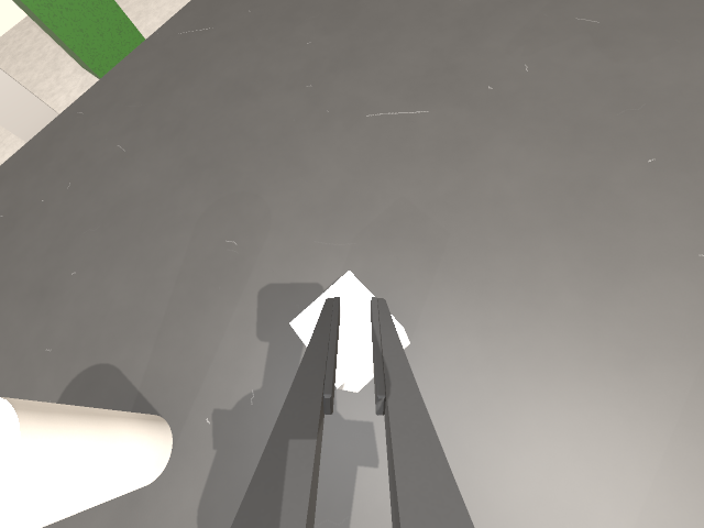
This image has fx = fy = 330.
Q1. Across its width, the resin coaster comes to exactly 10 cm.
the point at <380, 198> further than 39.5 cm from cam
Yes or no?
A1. no

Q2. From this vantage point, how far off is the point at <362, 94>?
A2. 33.9 cm

